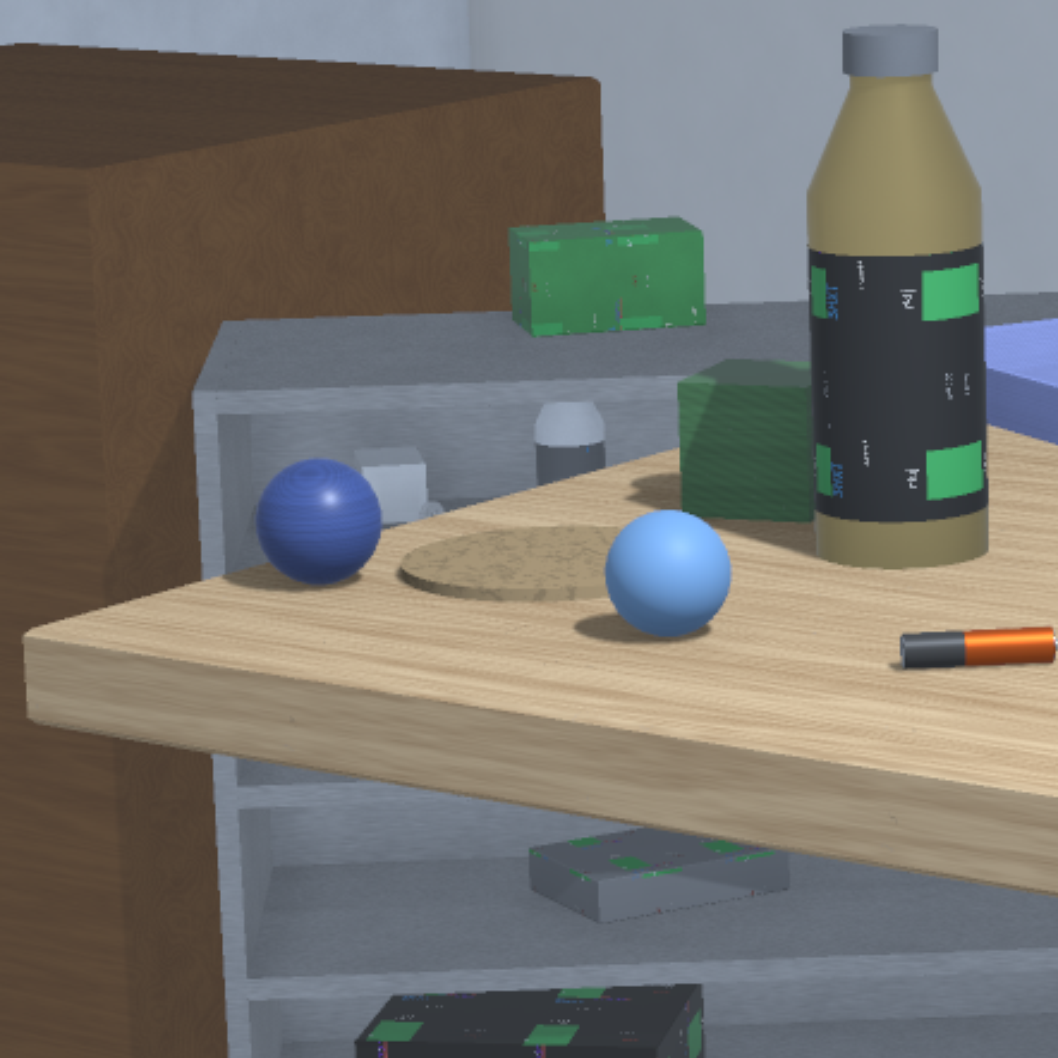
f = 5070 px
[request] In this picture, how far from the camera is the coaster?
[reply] approximately 1.6 metres
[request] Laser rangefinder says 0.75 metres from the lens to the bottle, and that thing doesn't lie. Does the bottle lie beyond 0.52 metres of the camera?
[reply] yes
